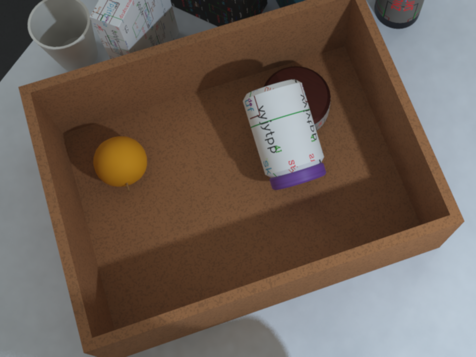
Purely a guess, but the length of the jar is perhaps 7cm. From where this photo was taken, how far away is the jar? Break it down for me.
True size ≈ 11.3 cm
Edge pixels: (270, 85), (300, 183)
Size in pixels = √((300 - 270)² + (183 - 85)²) = 102 px
Focal length ≈ 680 px
Distance from the camera = focal length × true size / size in pixels = 680 × 11.3 / 102 = 75.3 cm
